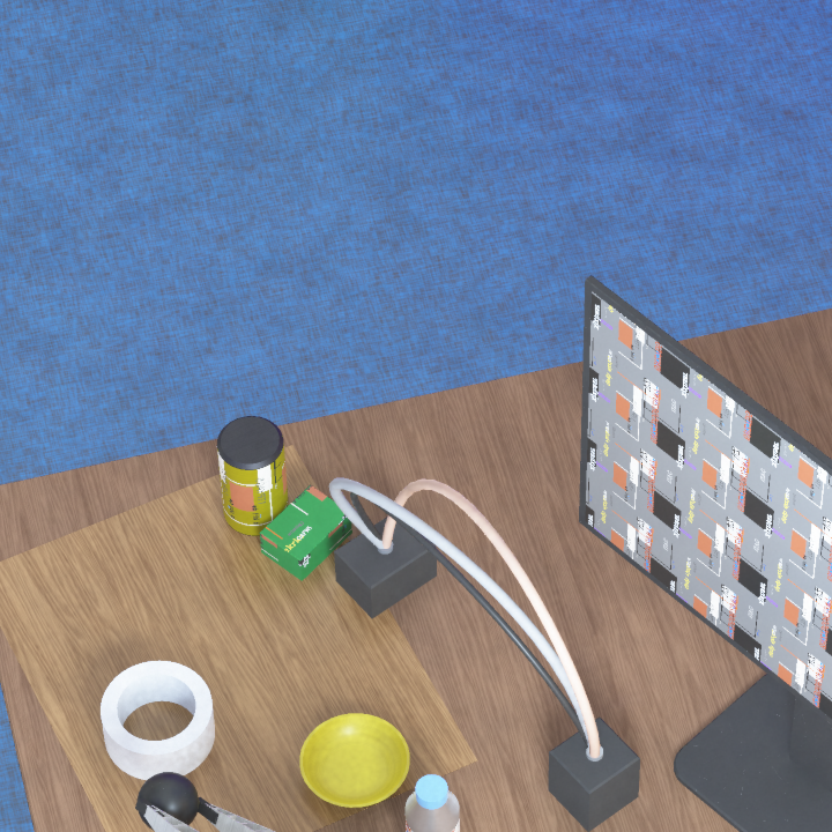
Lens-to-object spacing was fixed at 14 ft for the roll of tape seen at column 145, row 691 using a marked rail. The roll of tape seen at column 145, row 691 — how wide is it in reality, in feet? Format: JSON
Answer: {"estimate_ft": 0.4}
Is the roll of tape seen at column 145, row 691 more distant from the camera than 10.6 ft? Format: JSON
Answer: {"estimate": true}
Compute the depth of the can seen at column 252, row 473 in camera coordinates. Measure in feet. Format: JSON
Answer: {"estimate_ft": 14.2}
